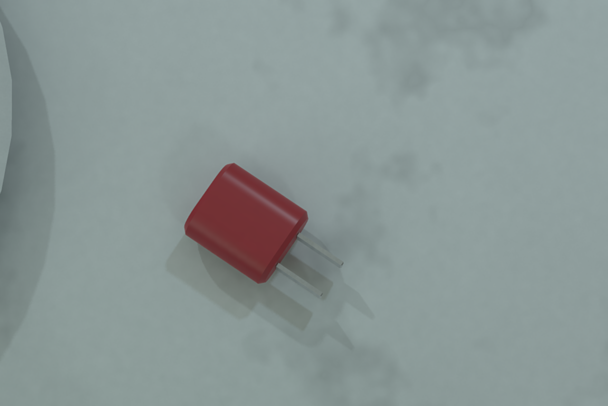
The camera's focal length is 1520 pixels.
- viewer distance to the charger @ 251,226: 51.1 cm
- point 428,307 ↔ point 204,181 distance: 9 cm
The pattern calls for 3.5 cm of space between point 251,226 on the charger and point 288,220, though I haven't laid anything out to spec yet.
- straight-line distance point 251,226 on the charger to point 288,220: 1.3 cm
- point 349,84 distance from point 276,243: 6.9 cm
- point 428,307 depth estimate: 52.7 cm
